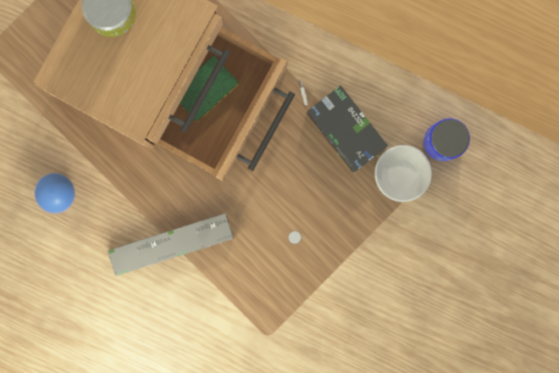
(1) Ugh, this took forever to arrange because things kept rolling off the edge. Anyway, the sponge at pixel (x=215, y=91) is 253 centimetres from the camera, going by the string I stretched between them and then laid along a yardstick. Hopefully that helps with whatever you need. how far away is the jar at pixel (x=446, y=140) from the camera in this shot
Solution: about 246 centimetres
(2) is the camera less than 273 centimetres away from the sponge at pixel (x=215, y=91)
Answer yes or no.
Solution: yes
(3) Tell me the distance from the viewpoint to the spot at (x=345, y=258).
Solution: about 257 centimetres
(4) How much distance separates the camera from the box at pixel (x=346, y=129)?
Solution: about 251 centimetres
